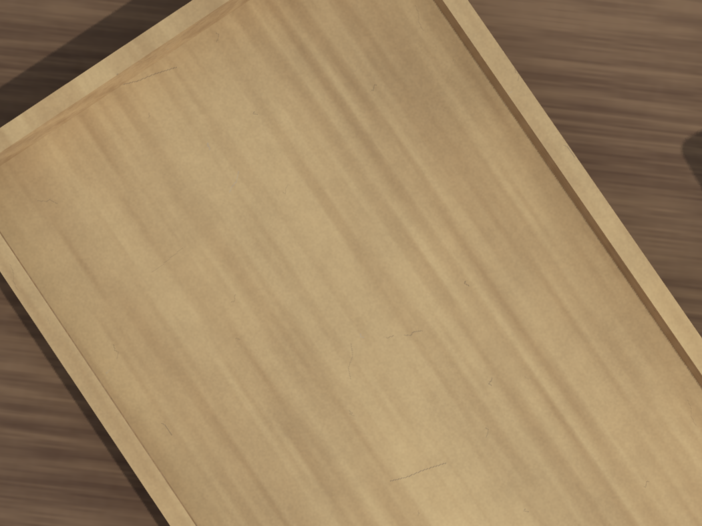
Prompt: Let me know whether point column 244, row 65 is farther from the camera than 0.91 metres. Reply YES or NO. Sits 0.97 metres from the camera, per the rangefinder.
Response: YES.

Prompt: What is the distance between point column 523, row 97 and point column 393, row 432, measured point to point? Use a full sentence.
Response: A straight line from point column 523, row 97 to point column 393, row 432 would be 0.1 metres long.

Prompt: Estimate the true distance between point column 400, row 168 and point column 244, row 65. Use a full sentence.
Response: In the real scene, point column 400, row 168 and point column 244, row 65 are separated by 0.05 metres, point to point.

